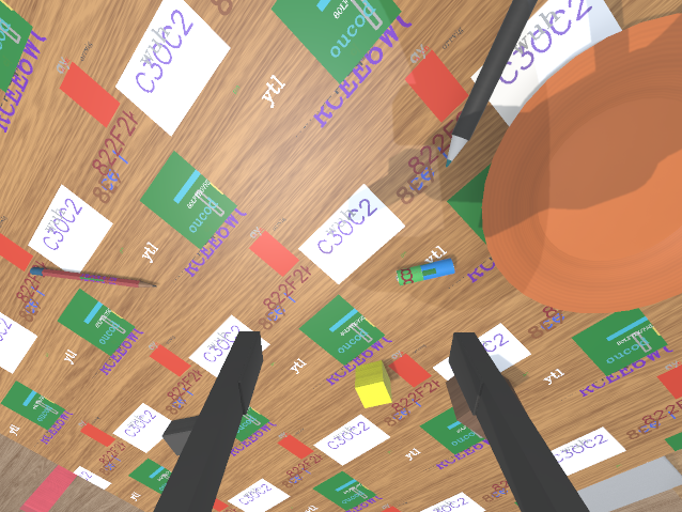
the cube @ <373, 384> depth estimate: 314 millimeters
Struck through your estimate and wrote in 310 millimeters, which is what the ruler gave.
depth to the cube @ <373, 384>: 310 millimeters
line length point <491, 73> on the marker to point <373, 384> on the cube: 278 millimeters
